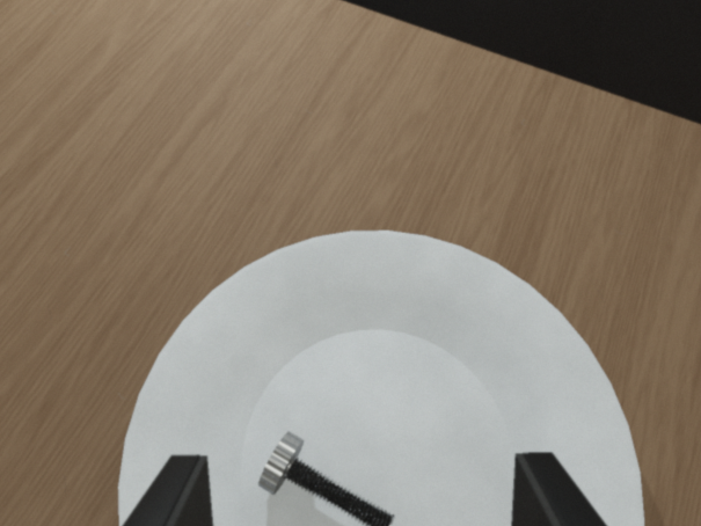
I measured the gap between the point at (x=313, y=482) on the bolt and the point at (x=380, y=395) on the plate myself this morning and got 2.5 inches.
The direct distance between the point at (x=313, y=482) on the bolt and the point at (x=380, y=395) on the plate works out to 2.5 inches.
